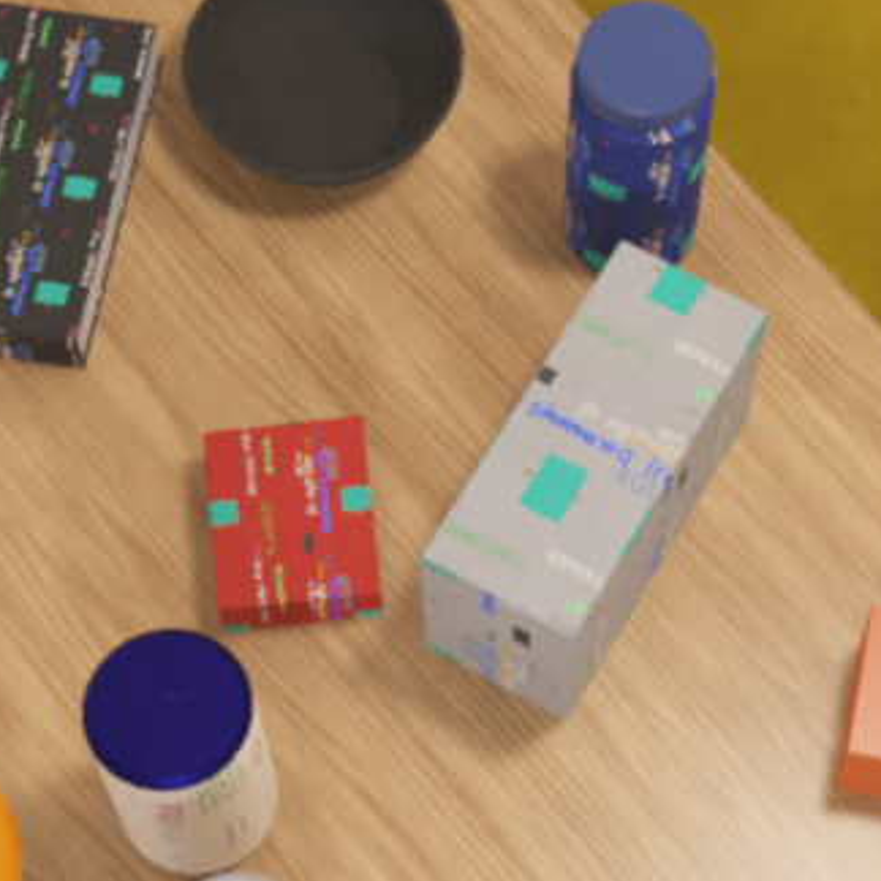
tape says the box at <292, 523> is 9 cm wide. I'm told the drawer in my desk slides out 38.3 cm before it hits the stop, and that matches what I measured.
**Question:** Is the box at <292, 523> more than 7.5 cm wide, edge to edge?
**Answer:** yes

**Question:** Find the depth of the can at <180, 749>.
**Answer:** 132.3 cm

